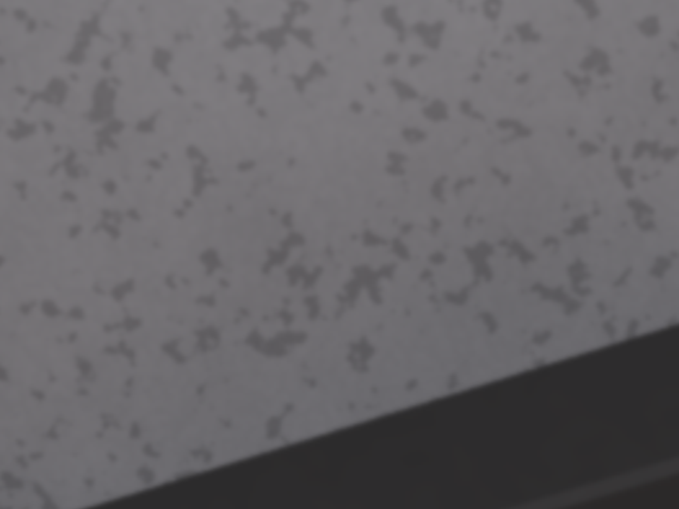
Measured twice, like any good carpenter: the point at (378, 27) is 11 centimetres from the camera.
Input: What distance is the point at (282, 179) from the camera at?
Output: 11 centimetres.
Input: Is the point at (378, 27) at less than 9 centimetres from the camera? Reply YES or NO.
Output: NO.
